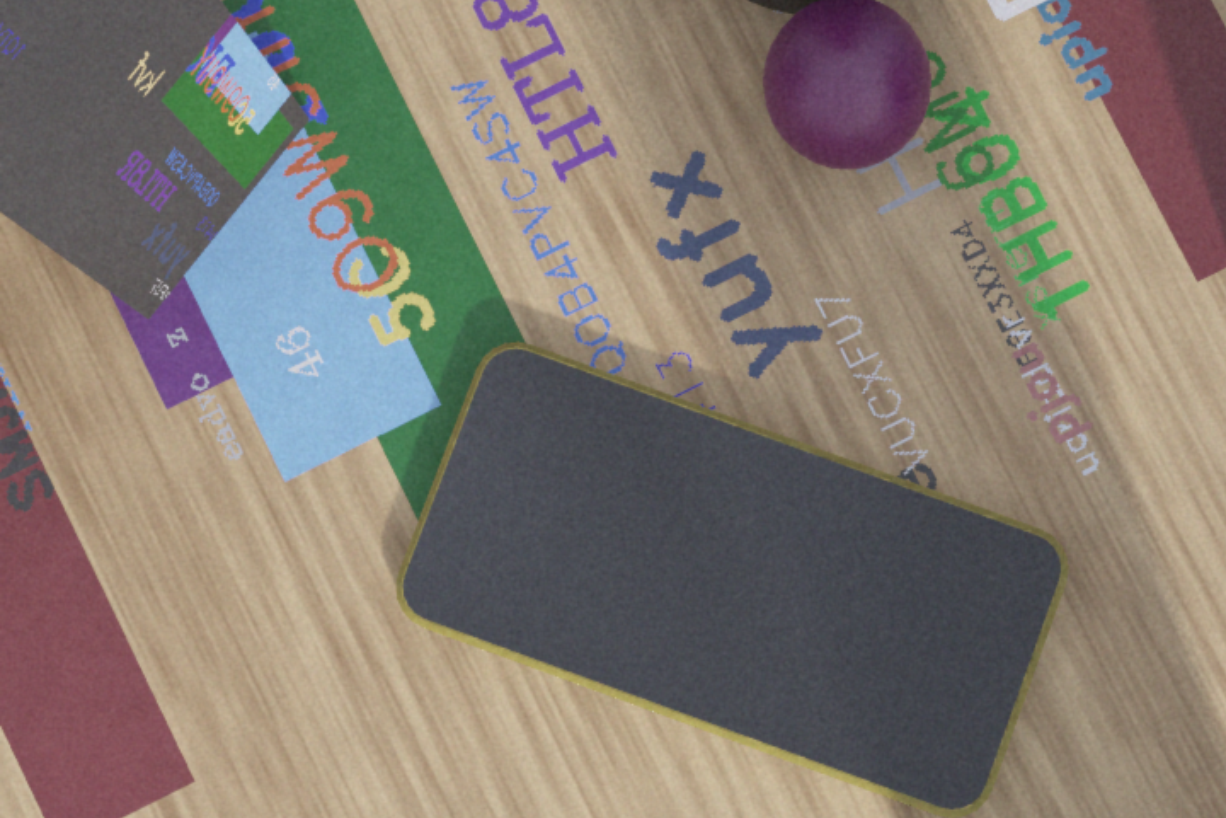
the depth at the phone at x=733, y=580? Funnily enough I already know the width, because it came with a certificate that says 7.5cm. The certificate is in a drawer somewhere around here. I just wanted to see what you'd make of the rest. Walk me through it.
Physical size: about 7.5 cm (given)
Edge pixels: (680, 722), (784, 437)
Size in pixels = sqrt((784 - 680)^2 + (722 - 437)^2) = 303 px
Focal length: about 2170 px
Depth = focal length * physical size / size in pixels = 2170 * 7.5 / 303 = 53.7 cm
